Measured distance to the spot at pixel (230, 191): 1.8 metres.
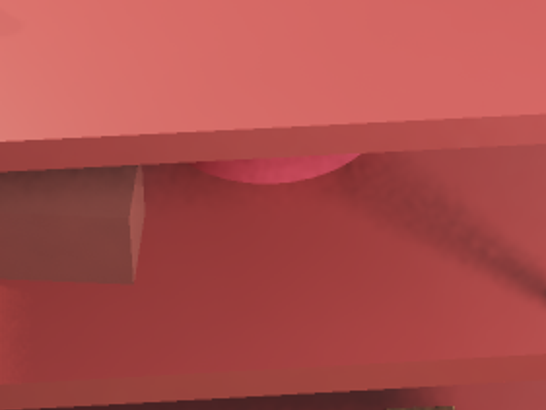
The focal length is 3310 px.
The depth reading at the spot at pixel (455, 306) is 1.7 metres.
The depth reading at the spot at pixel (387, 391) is 1.9 metres.
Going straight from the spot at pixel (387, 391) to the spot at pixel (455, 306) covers 0.2 metres.
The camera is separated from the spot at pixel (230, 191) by 1.8 metres.
